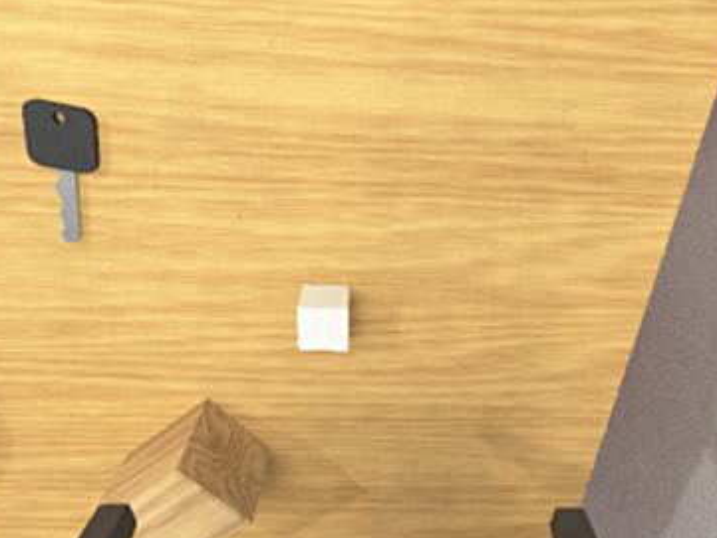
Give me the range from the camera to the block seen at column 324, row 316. 187 millimeters
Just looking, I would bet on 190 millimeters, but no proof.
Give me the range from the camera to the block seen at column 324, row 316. 187 millimeters
